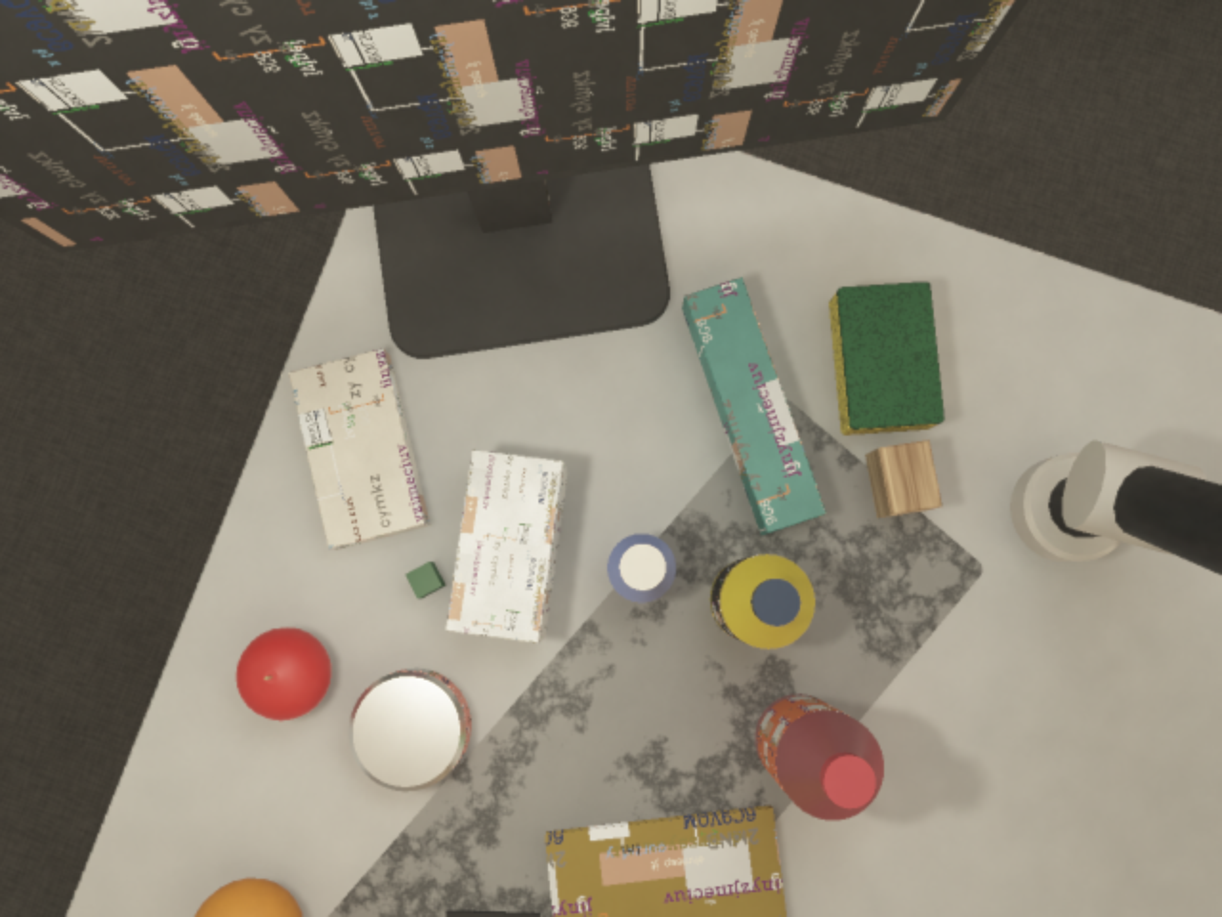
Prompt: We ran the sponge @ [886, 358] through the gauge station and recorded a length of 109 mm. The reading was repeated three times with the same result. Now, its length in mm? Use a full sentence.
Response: The overall length of the sponge @ [886, 358] works out to 109 mm.

